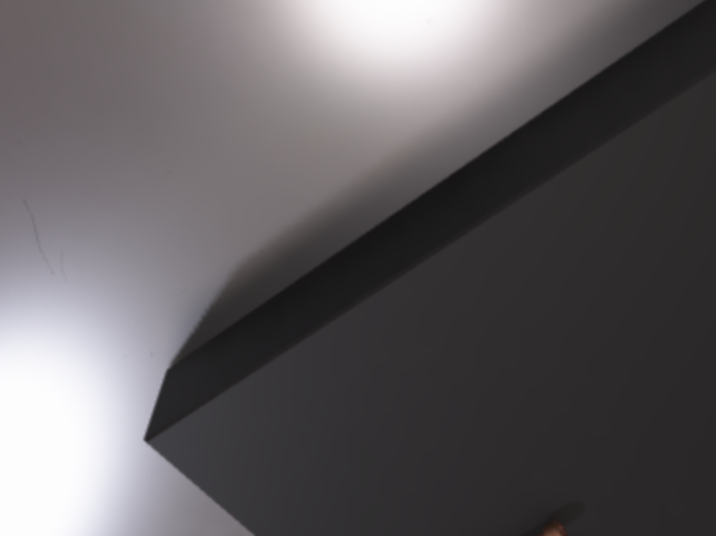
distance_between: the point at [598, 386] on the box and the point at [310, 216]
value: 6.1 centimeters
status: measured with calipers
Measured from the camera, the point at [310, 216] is 14.9 centimeters away.
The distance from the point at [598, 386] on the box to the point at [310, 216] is 6.1 centimeters.
